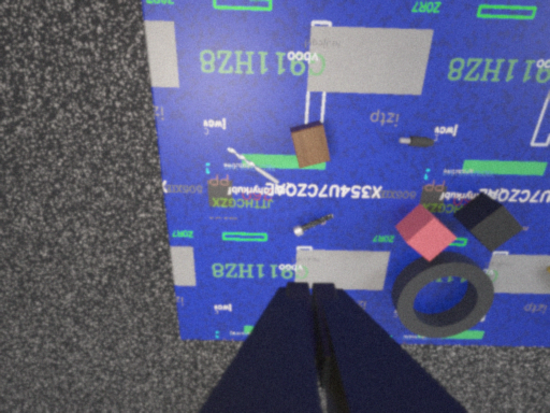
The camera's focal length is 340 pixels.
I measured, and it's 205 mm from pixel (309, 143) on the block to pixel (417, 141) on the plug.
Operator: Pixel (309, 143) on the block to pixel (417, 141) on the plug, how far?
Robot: 205 mm
